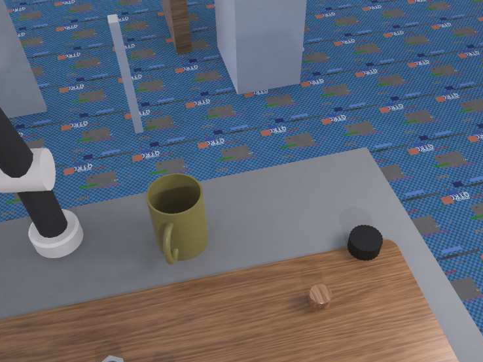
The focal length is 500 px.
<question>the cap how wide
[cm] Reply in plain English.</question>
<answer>The width across the cap works out to 5 centimeters.</answer>
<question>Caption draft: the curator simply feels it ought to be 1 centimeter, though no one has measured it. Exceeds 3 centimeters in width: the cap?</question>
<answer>yes</answer>
